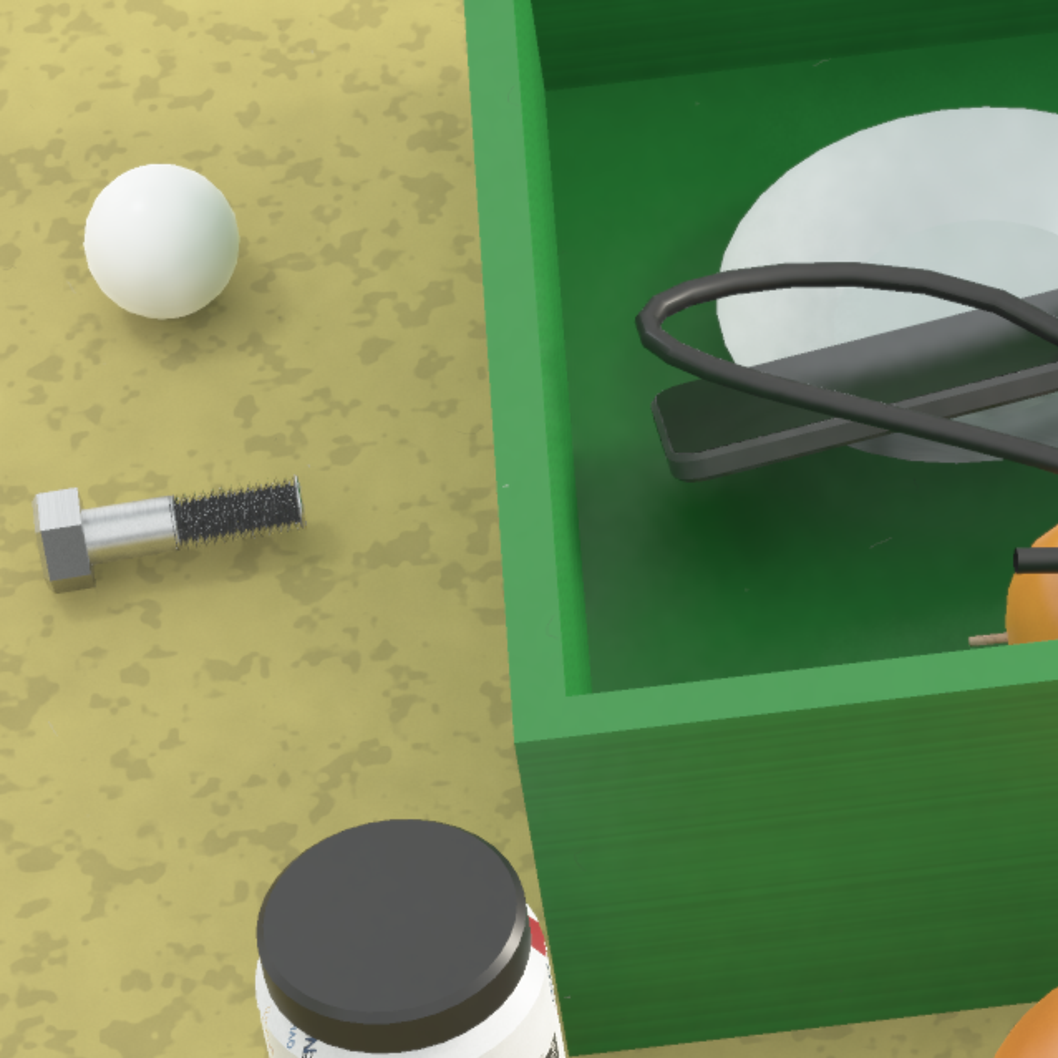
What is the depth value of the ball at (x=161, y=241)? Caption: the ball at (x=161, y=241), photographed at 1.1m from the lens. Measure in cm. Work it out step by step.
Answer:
Depth = 110.0 cm (given)
No estimate is needed, so the answer is 110.0 cm.
